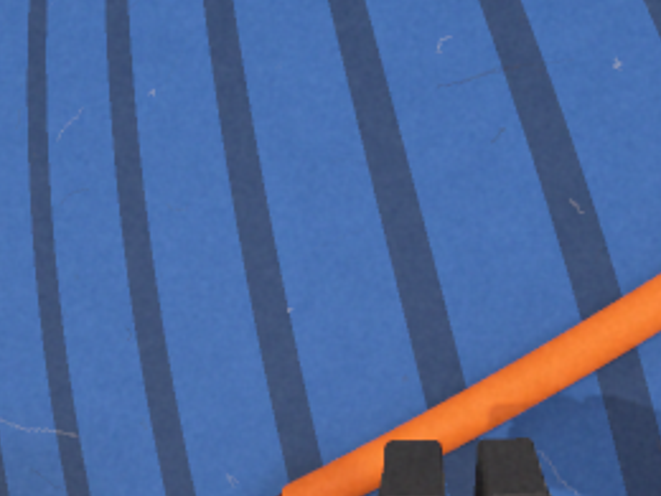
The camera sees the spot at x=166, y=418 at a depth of 18.2 cm.
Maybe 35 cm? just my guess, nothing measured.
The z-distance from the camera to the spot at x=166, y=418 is 18.2 cm.
